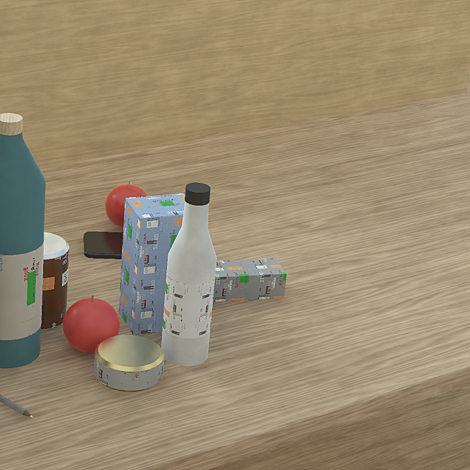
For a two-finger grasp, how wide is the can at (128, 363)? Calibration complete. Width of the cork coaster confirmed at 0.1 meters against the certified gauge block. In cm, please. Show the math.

Depth ≈ 170.3 cm
Opposite edges: (94, 363), (163, 363)
Span in the image = 163 - 94 = 69 px
Focal length ≈ 1410 px
Real span = depth · span in the image / focal length = 170.3 · 69 / 1410 = 8.3 cm
